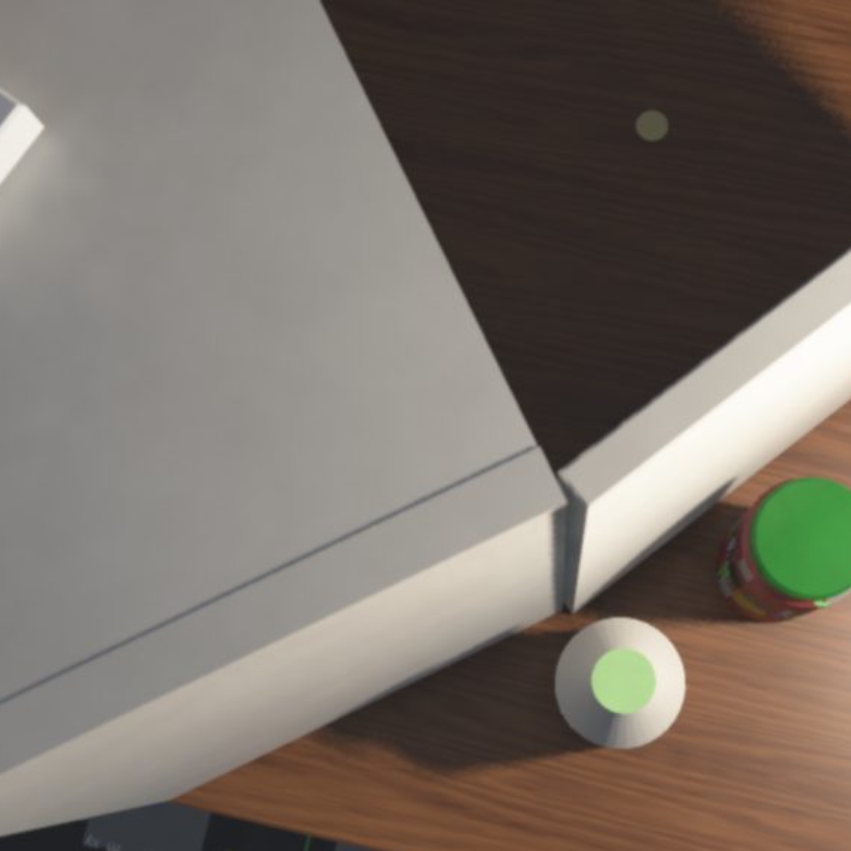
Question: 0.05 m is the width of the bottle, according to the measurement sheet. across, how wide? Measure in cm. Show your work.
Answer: Actual size: about 5.0 cm, as given
No estimate is needed, so the answer is 5.0 cm.
